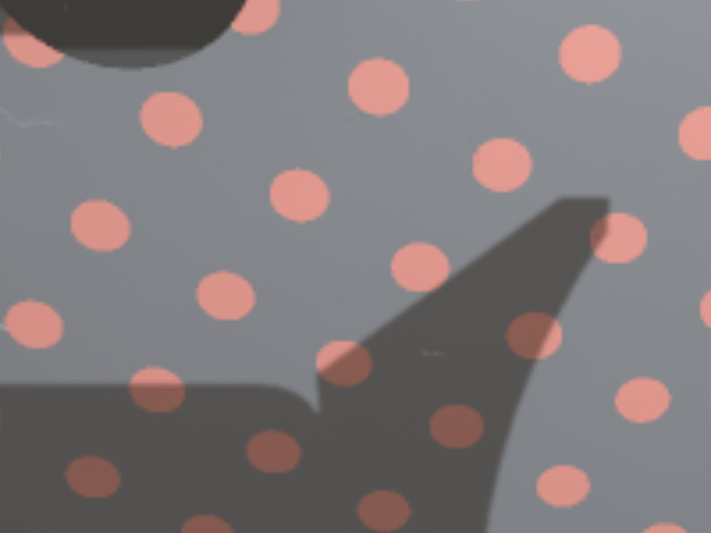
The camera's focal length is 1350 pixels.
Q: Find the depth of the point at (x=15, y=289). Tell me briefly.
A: Roughly 23.4 centimeters.
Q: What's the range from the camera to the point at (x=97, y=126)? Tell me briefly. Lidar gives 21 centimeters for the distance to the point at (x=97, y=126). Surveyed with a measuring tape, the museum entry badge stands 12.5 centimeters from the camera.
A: I'll go with the given 21 centimeters.
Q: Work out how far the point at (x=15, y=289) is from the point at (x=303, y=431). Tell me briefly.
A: It comes to 5.3 centimeters.
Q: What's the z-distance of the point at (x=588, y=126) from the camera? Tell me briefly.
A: The depth is 20.2 centimeters.
